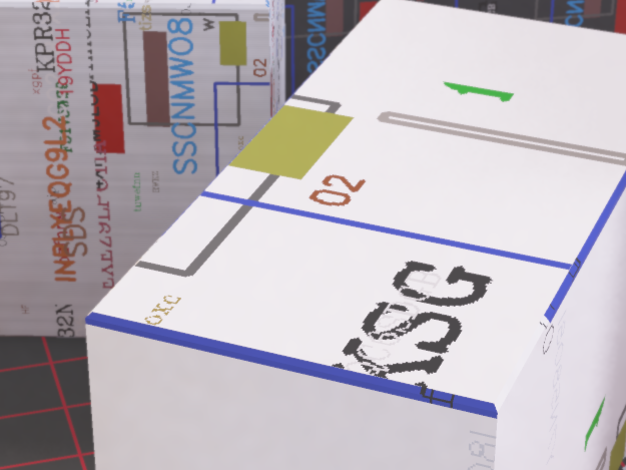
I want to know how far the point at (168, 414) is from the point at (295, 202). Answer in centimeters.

around 4.4 centimeters

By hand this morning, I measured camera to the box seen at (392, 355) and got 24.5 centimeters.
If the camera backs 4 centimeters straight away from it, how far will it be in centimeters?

28.5 centimeters

